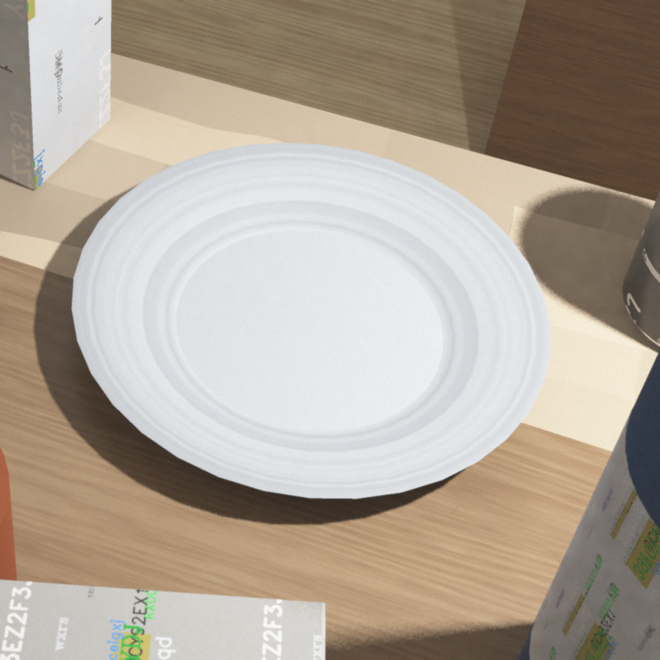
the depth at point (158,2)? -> Approx. 209.3 centimeters
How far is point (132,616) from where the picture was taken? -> Approx. 29.5 centimeters
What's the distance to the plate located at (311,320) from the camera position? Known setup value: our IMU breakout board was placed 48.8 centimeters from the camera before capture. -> Approx. 61 centimeters
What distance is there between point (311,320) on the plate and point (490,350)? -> Approx. 8 centimeters
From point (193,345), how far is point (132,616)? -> Approx. 30.2 centimeters
